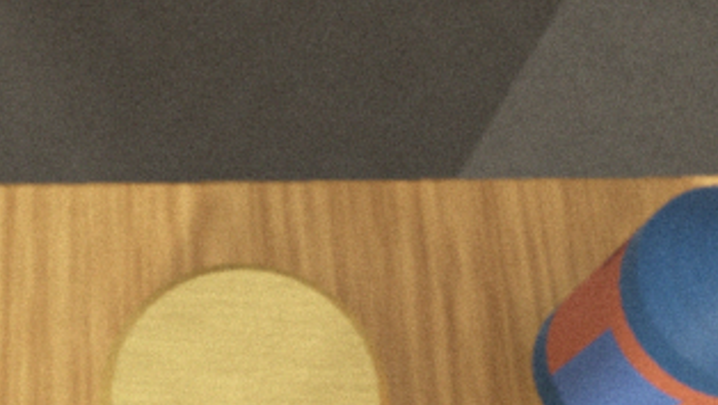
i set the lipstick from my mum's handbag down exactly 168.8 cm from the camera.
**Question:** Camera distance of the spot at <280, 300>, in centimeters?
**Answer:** The distance from the camera to the spot at <280, 300> is 32.5 cm.

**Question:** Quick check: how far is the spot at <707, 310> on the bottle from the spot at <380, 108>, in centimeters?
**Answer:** The distance from the spot at <707, 310> on the bottle to the spot at <380, 108> is 76.1 cm.

